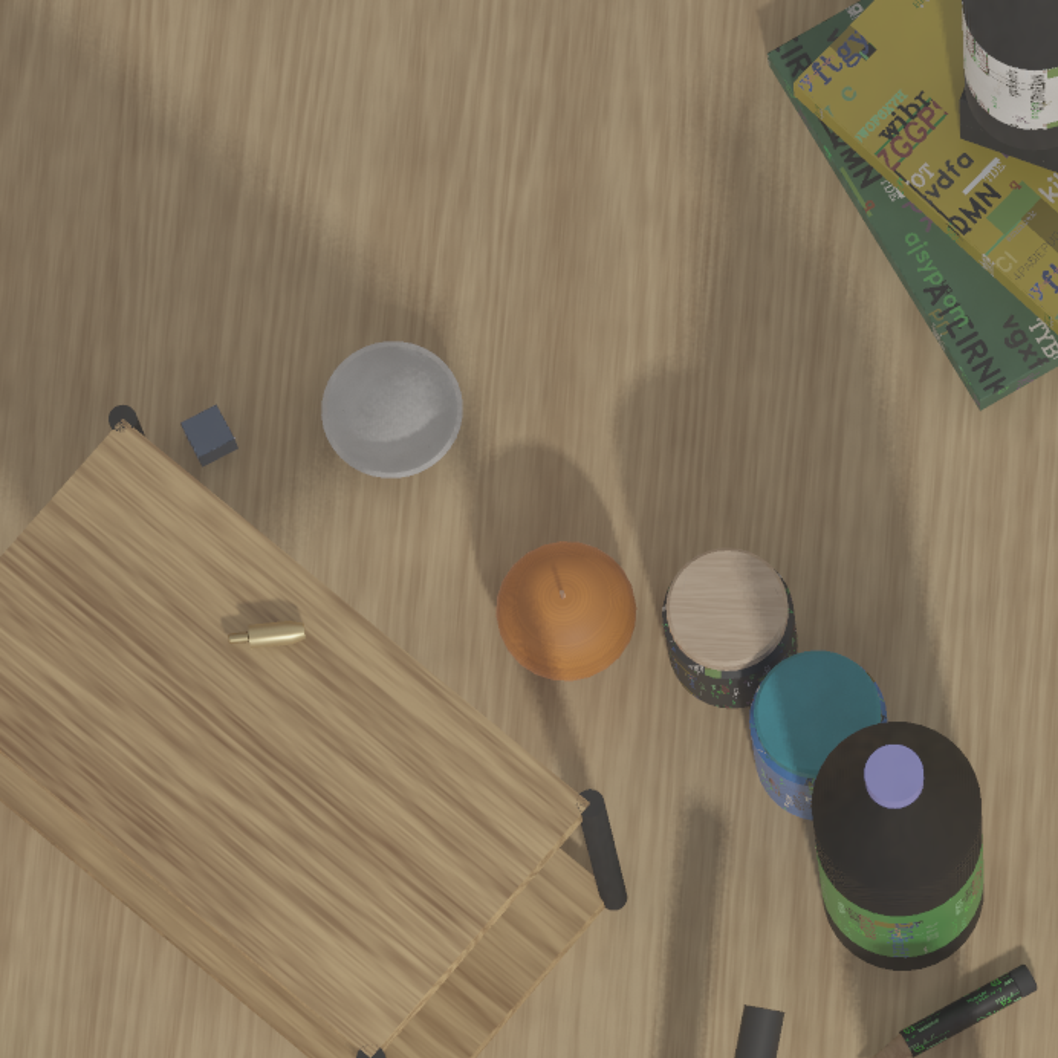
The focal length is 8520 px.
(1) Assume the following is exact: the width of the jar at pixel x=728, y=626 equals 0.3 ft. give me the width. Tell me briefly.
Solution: 0.3 ft wide.
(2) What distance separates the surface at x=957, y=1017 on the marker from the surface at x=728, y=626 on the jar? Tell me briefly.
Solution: It comes to 1.1 ft.
